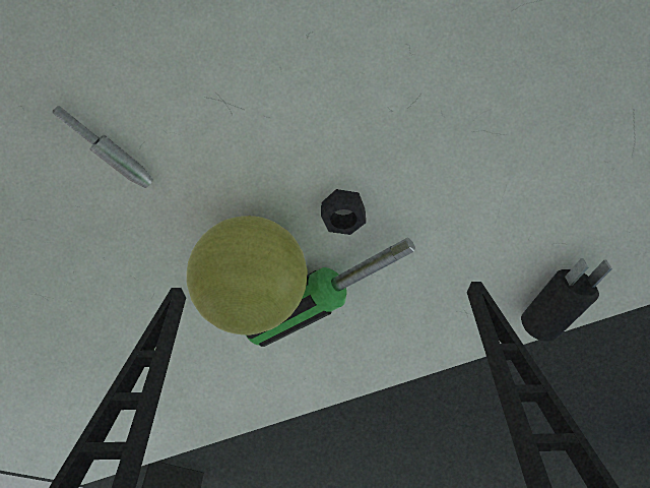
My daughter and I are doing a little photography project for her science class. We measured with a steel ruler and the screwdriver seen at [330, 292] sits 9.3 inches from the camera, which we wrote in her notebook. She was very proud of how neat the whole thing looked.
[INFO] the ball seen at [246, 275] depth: 7.1 inches.
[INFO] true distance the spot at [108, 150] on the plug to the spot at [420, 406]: 93.7 inches.
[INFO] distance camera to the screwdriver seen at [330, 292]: 9.3 inches.
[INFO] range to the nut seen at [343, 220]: 8.6 inches.
